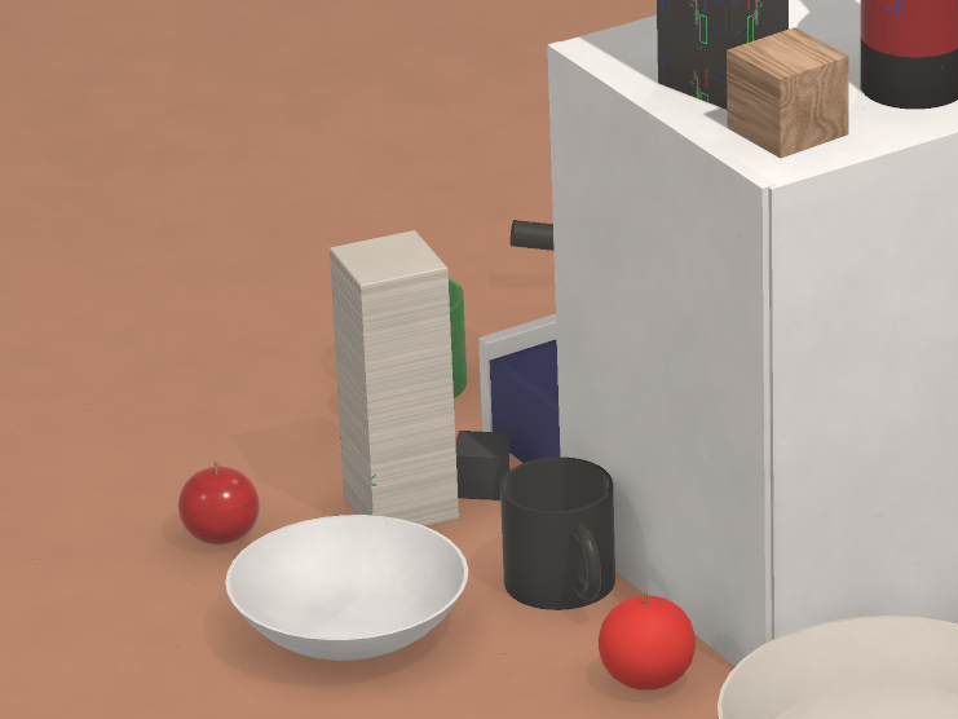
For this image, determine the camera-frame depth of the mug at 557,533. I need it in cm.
Roughly 358 centimetres from the viewpoint.
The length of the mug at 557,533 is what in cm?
Around 12 centimetres, longest side.
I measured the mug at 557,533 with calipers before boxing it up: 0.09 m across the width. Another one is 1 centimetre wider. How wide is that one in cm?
Going by the figure you gave, it's 10 centimetres.
